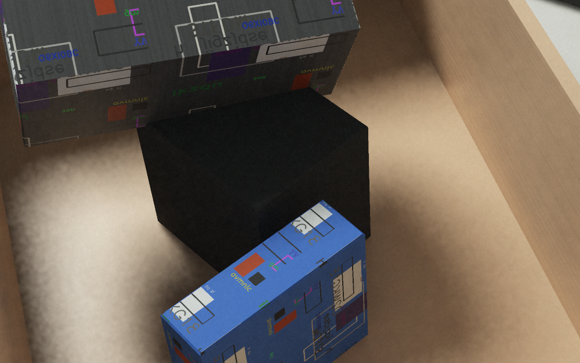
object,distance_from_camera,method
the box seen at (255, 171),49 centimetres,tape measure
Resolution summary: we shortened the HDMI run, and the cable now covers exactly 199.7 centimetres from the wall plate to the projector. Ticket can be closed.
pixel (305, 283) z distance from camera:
46.1 centimetres
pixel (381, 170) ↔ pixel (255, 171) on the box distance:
10.9 centimetres
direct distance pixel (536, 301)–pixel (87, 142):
23.1 centimetres
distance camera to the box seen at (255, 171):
49 centimetres
